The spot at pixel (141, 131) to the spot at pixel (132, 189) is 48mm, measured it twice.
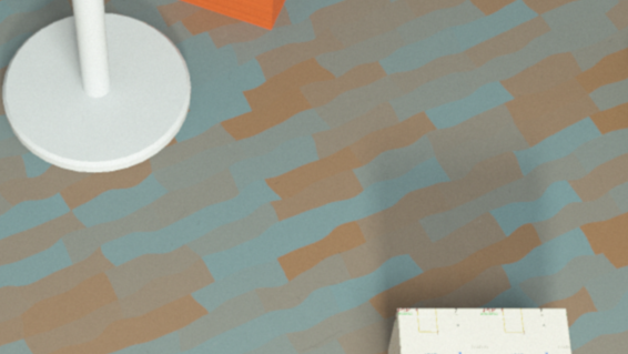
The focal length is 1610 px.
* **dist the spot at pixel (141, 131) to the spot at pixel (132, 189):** 48mm.
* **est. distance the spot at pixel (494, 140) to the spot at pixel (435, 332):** 230mm.
